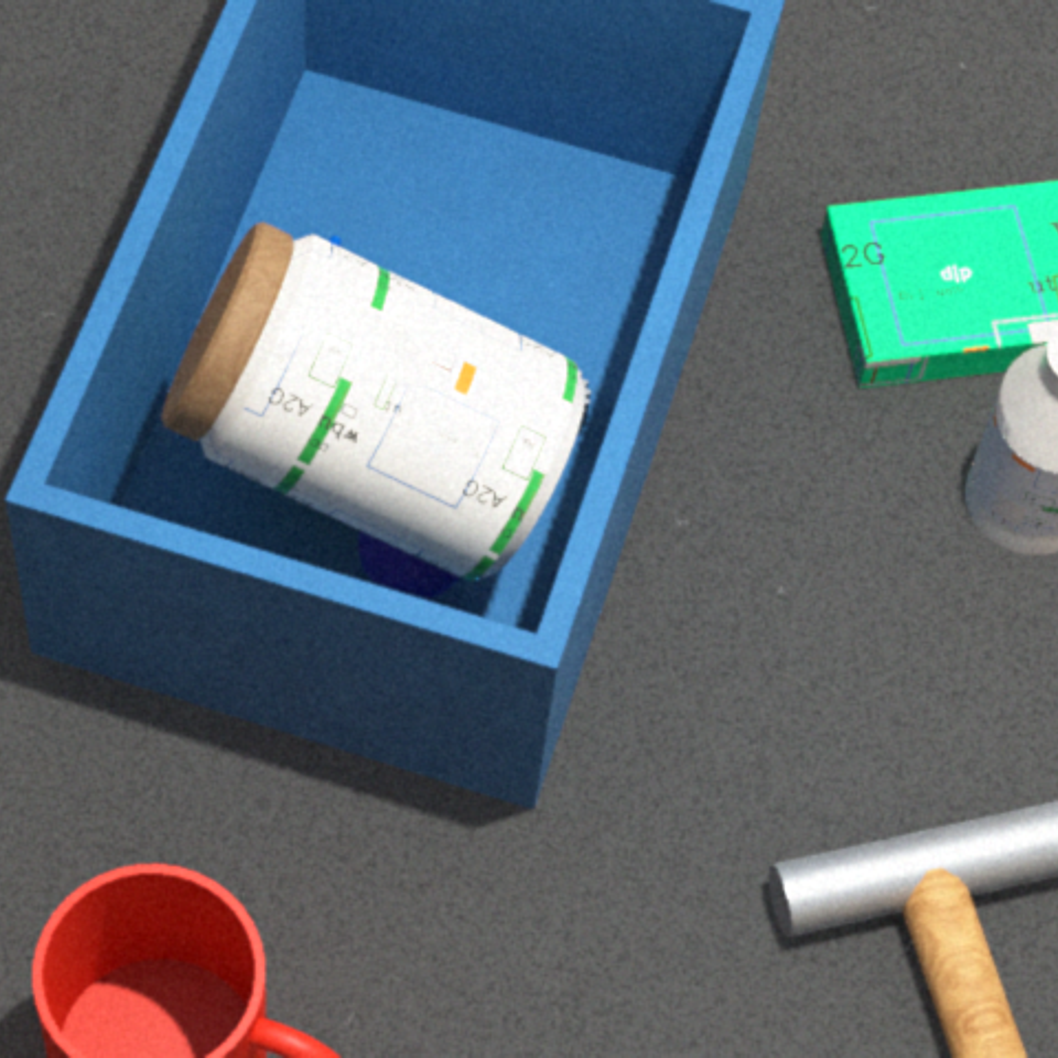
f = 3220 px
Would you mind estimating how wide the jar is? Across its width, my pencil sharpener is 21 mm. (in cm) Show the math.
Depth ~ 113.4 cm
Edges: (324, 513), (429, 292)
Apparent size = sqrt((429 - 324)**2 + (513 - 292)**2) = 245 px
Actual size = depth * apparent size / focal length = 113.4 * 245 / 3220 = 8.6 cm
